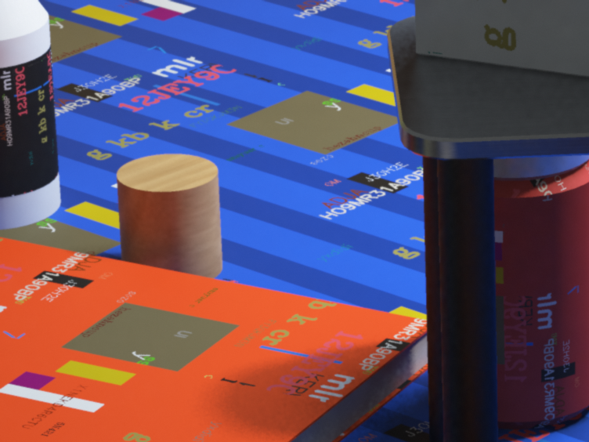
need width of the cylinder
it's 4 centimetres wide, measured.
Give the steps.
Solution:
True size = 4.0 cm (from the question)
Answer: 4.0 cm
